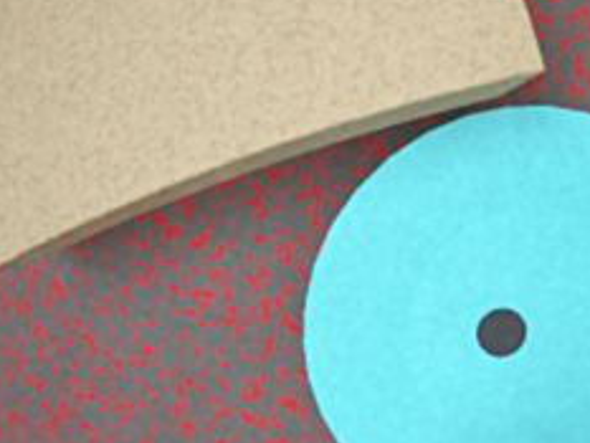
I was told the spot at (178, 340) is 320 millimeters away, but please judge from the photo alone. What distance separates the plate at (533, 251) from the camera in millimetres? Close to 215 millimeters.
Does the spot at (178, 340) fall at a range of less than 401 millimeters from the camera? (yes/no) Yes.
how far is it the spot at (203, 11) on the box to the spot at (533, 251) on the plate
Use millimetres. Close to 173 millimeters.
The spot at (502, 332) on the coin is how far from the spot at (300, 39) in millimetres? Close to 161 millimeters.
